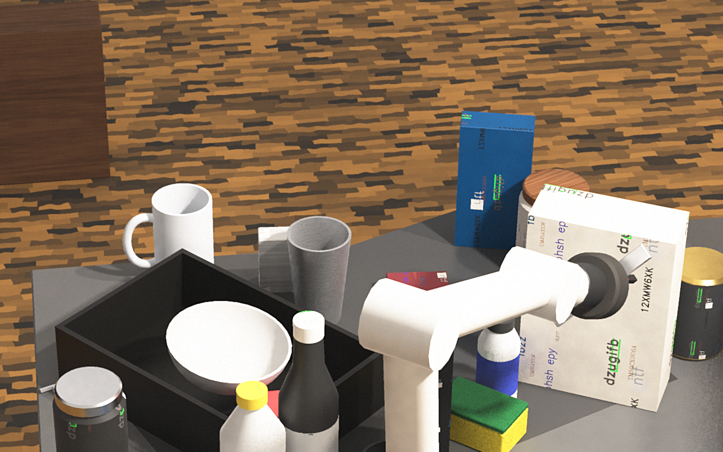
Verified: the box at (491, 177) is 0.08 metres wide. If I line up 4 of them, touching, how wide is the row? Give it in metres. 0.32 metres.
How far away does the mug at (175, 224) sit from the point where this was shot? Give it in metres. 2.45 metres.
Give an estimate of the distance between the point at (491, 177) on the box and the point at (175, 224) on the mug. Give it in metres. 0.39 metres.
